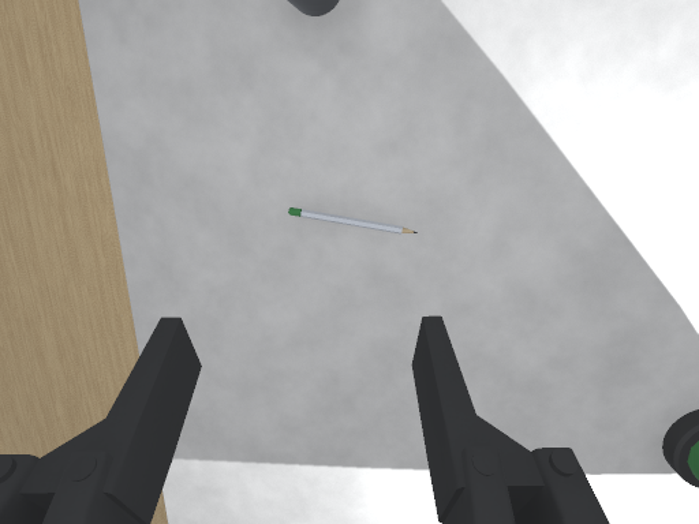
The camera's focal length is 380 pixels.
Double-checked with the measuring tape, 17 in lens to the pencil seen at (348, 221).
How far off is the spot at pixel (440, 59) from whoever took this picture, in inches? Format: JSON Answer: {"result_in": 15}
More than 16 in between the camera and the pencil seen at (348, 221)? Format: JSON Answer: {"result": true}
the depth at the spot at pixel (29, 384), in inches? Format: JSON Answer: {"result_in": 66}
